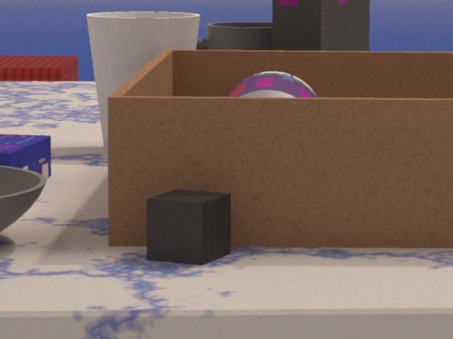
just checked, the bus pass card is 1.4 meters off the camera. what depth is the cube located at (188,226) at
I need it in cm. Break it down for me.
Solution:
True span ≈ 4.1 cm
Edges: (147, 227), (230, 227)
Apparent span = 230 − 147 = 83 px
Focal length ≈ 1620 px
Distance from the camera = focal length × true span ÷ apparent span = 1620 × 4.1 ÷ 83 = 80.0 cm
